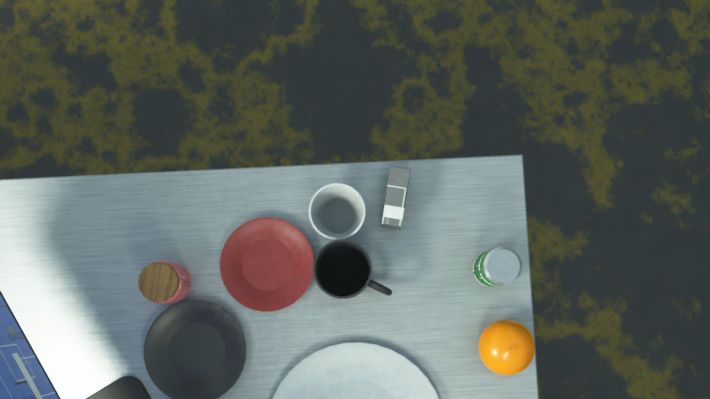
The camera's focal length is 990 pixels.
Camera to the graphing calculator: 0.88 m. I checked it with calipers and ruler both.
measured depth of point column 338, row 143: 2.12 m
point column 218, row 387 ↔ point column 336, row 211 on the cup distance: 0.31 m
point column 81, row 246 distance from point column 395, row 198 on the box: 0.48 m
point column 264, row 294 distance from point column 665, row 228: 1.02 m
